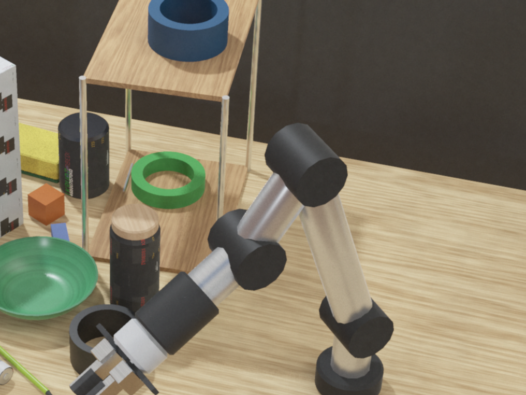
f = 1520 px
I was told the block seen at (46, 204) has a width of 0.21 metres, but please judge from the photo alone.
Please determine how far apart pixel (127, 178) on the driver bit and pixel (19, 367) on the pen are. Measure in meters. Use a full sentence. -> The Euclidean distance from pixel (127, 178) on the driver bit to pixel (19, 367) on the pen measures 0.42 metres.
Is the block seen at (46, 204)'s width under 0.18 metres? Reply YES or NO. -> YES.
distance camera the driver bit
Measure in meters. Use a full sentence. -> Along the camera's viewing axis, the driver bit is 2.25 metres out.
